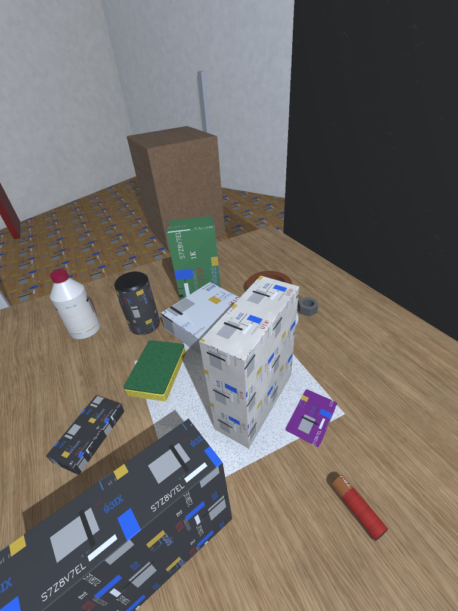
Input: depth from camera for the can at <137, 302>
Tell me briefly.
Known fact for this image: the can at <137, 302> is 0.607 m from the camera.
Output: 0.607 m, as you mentioned.
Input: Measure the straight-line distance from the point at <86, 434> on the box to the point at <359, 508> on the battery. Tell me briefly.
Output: Straight line: 0.386 m.
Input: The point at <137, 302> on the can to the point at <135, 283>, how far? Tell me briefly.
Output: Straight line: 0.038 m.
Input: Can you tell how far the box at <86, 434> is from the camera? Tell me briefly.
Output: 0.469 m from the camera.
